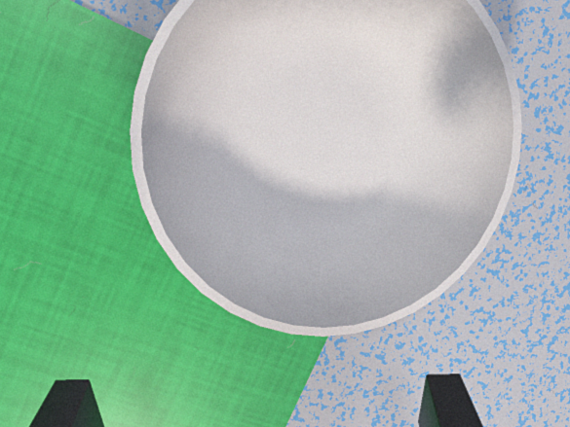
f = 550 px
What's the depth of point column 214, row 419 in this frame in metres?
about 0.218 m
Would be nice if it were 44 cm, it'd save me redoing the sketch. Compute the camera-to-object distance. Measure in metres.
about 0.218 m
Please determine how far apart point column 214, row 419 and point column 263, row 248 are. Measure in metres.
about 0.075 m
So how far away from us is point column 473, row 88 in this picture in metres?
about 0.188 m
